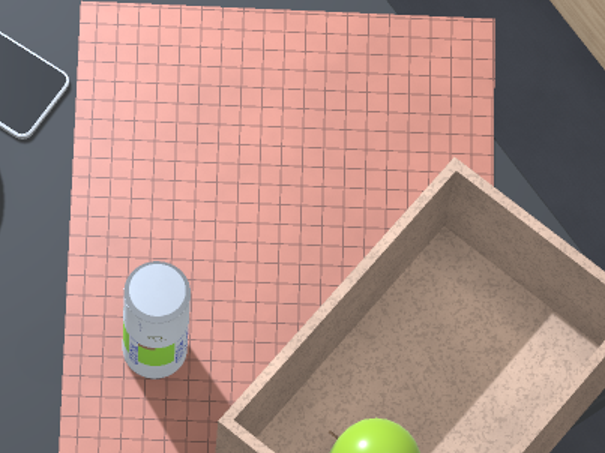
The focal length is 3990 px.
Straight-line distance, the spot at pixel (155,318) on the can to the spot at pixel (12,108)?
0.29 m
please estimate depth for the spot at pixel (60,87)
3.38 m
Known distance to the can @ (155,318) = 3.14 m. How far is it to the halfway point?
1.57 m
